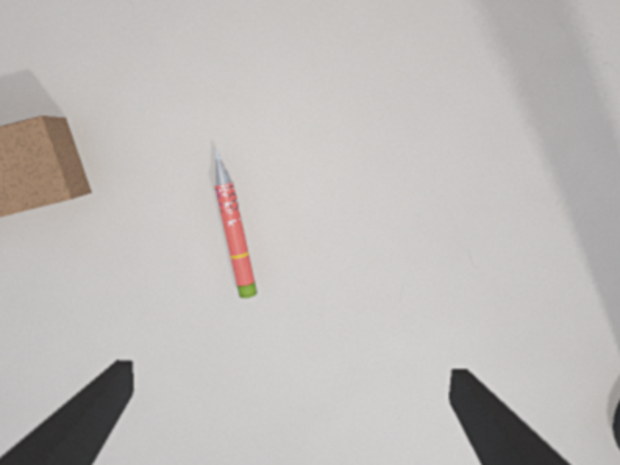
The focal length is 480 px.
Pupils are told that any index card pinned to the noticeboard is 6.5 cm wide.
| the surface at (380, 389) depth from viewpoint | 33.6 cm |
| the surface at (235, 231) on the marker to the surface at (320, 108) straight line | 9.2 cm |
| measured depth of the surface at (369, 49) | 29.1 cm |
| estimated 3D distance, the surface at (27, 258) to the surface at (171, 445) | 16.2 cm |
